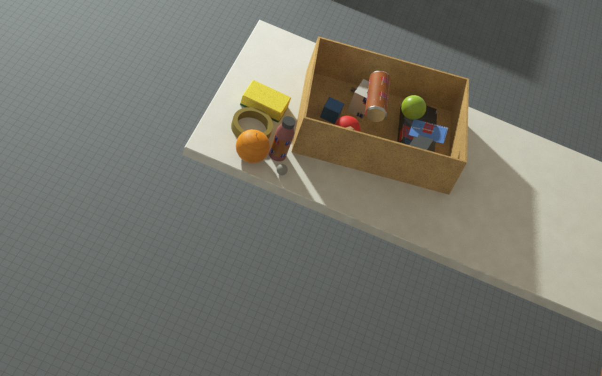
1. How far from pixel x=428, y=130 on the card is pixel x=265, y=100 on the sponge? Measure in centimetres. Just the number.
40
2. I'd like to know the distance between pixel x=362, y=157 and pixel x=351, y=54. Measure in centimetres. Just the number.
31
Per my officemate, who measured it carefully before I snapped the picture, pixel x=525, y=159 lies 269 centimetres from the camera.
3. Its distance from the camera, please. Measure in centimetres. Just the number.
269
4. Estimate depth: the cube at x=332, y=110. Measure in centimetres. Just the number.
256
